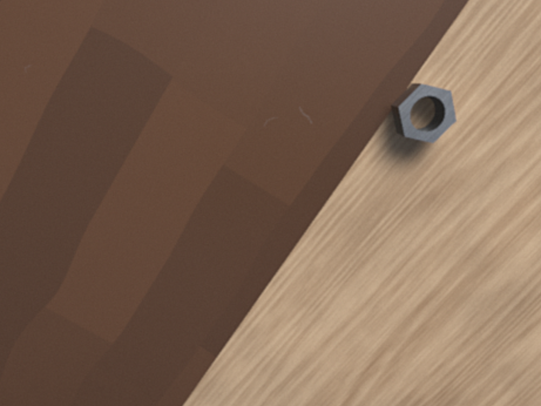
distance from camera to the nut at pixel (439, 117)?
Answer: around 18.8 centimetres
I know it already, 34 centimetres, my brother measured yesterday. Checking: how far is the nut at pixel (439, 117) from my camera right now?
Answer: 34 centimetres
